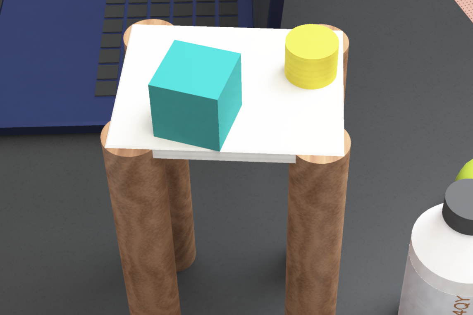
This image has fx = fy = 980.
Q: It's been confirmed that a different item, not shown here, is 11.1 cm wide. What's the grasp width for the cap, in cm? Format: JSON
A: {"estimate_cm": 2.6}
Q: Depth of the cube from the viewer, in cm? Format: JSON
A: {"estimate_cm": 44.1}
